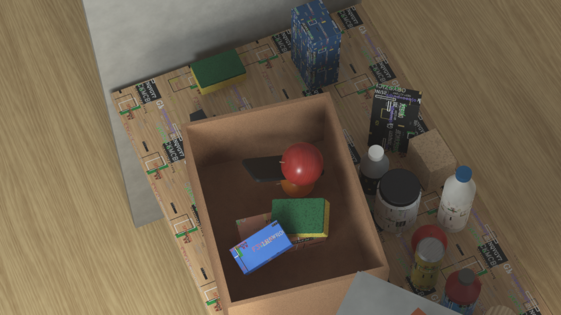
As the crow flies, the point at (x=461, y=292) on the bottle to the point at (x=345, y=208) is 1.1 feet.
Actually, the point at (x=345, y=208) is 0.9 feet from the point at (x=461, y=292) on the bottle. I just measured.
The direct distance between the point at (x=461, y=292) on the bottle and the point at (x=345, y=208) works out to 0.9 feet.
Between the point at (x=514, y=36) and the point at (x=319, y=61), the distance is 3.1 feet.
